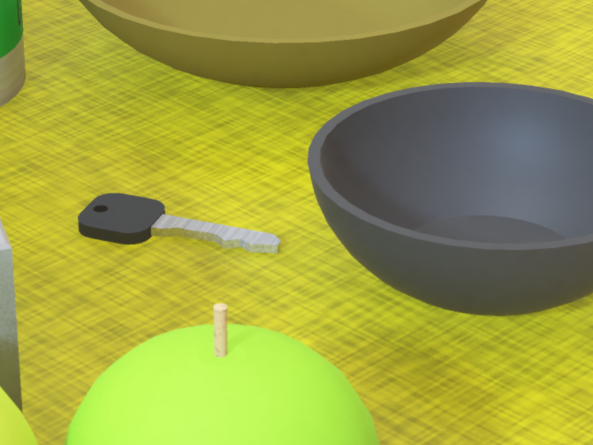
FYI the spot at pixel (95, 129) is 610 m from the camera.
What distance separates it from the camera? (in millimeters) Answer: I think there's been a mix-up: it looks like 614 millimeters, not 610 m.
